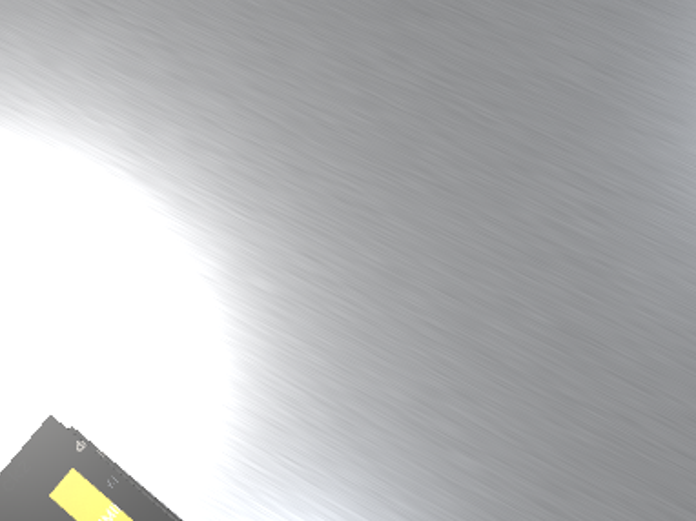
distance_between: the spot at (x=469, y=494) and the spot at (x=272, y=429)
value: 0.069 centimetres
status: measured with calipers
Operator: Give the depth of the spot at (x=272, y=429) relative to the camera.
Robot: The depth is 40.3 centimetres.
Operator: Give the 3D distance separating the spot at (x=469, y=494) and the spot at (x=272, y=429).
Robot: That 0.069 centimetres doesn't fit this picture. I'd estimate 9 centimetres.
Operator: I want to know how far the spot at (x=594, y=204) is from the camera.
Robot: Somewhere near 43.8 centimetres.
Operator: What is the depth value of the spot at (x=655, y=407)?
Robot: It's roughly 40.8 centimetres from the lens.
